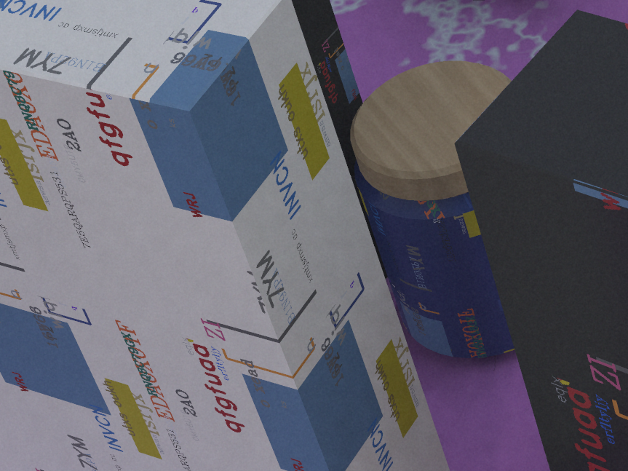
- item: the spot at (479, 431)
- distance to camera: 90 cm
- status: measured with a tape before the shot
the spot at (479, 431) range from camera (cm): 90
